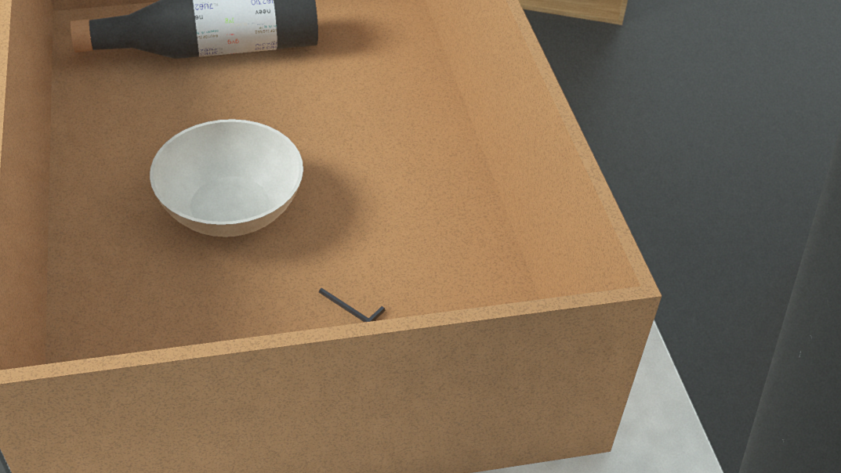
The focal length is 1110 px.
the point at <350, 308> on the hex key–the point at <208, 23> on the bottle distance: 339 millimetres.
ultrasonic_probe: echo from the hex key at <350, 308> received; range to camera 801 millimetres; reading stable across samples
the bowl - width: 115 millimetres.
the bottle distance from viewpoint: 974 millimetres.
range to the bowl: 895 millimetres.
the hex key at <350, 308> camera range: 801 millimetres.
